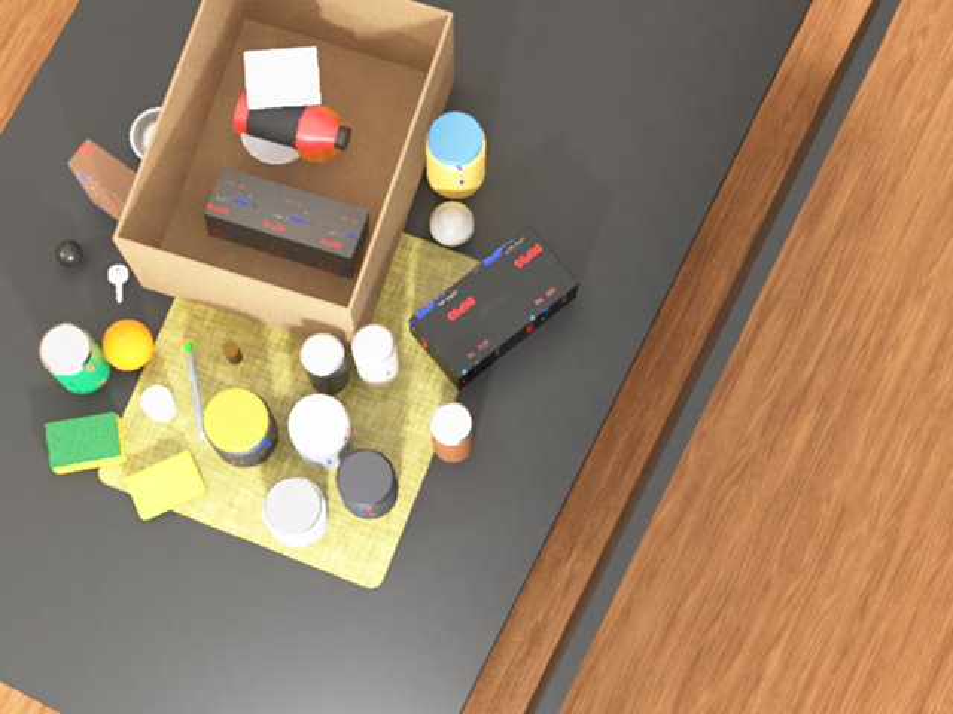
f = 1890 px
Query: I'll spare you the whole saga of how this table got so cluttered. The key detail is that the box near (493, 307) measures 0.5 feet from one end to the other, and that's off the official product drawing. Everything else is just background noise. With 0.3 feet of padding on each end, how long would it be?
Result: 1.1 feet
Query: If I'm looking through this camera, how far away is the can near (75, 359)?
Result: 5.7 feet
